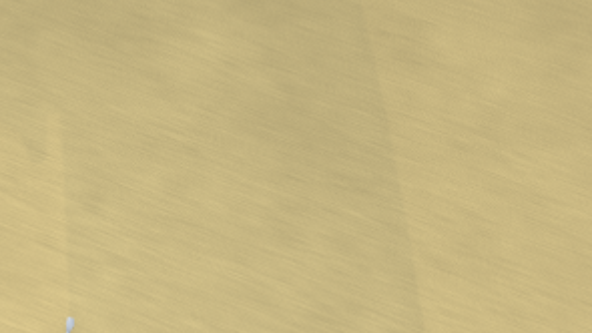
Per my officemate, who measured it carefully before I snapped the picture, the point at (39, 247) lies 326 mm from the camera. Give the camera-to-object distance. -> 326 mm, as you mentioned.
